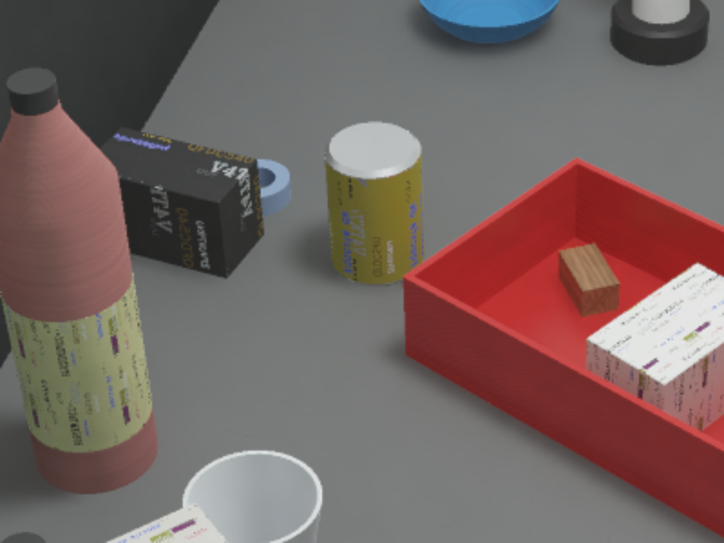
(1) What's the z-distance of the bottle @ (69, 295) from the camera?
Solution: 1.26 meters
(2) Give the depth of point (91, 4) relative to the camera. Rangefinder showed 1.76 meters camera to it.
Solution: 1.76 meters
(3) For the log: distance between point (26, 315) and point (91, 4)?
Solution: 0.56 meters
